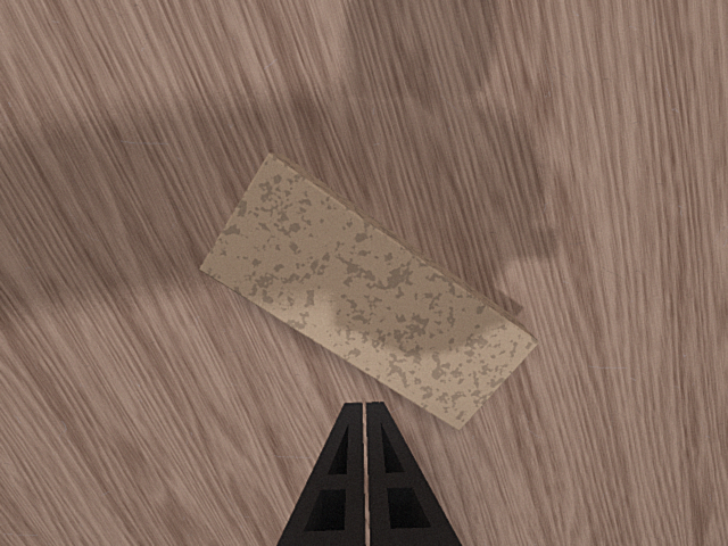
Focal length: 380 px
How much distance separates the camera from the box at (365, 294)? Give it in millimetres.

Roughly 143 mm.

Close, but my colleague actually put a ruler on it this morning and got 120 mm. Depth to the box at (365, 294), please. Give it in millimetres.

120 mm.

